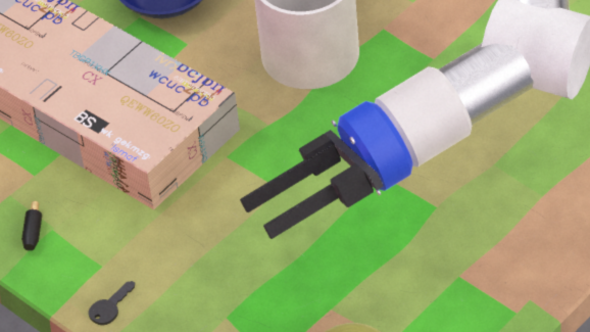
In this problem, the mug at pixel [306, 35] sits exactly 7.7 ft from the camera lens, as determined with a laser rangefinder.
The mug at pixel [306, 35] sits 7.7 ft from the camera.
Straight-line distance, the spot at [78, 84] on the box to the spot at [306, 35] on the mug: 0.8 ft.
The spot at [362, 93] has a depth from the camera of 7.9 ft.
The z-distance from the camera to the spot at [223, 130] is 7.7 ft.
